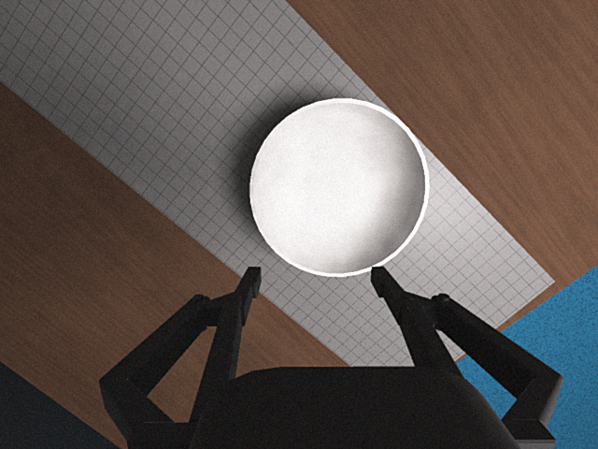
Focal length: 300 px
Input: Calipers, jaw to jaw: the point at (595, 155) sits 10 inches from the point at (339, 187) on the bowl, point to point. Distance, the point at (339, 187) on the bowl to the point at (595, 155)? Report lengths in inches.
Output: 10 inches
